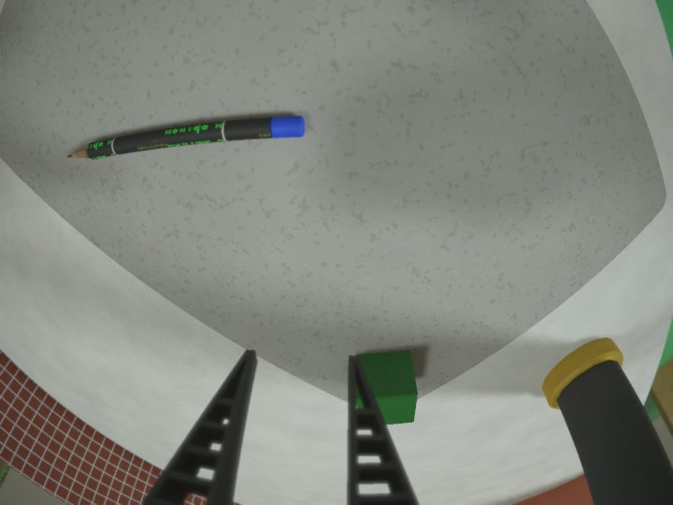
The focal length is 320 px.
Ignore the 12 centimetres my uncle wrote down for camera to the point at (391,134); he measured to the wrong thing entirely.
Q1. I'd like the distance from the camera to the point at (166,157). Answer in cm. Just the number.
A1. 15

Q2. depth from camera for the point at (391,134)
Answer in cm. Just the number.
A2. 14

